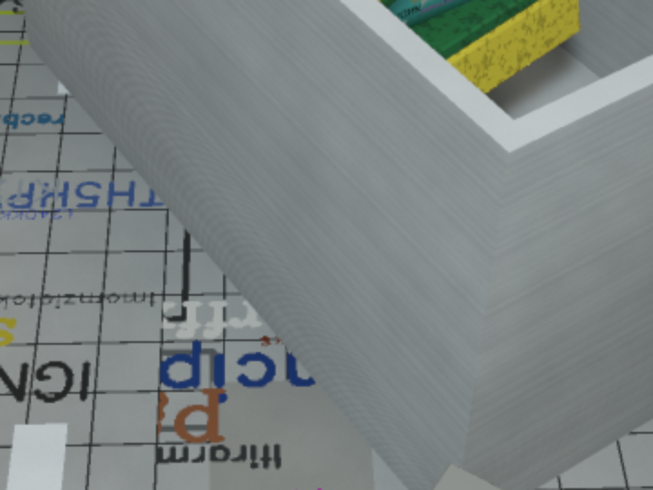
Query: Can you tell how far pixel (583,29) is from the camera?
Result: Approx. 62.3 centimetres.
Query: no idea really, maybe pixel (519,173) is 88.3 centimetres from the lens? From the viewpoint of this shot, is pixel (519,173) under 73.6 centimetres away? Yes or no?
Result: Yes.
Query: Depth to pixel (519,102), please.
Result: Approx. 61.5 centimetres.
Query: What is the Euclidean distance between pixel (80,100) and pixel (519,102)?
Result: Approx. 18.3 centimetres.
